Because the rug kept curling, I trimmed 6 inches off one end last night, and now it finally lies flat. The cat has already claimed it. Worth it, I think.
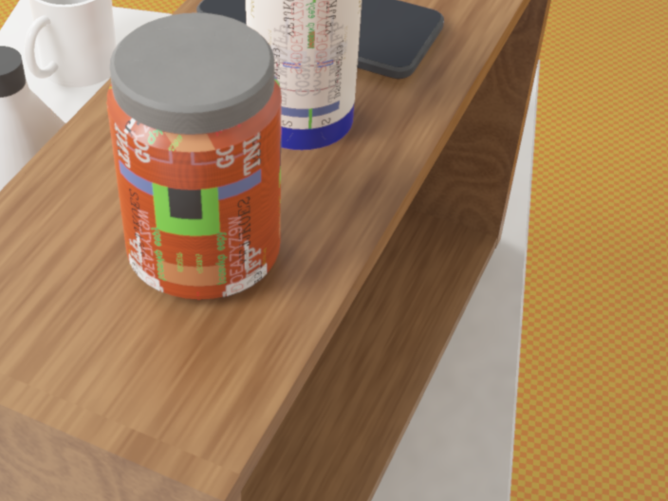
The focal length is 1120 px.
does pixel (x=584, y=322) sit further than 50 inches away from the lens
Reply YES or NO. YES
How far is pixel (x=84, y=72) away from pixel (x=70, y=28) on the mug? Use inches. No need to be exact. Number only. 2
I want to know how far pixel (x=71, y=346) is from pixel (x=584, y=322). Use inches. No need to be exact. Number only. 53
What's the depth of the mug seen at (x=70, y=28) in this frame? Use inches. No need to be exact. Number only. 42
